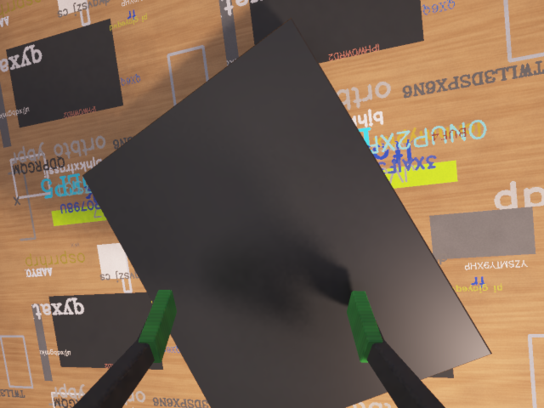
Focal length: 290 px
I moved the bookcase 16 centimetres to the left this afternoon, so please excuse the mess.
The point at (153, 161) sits 17 centimetres from the camera.
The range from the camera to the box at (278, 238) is 16 centimetres.
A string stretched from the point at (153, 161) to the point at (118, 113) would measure 6 centimetres.
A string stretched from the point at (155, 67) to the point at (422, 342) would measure 23 centimetres.
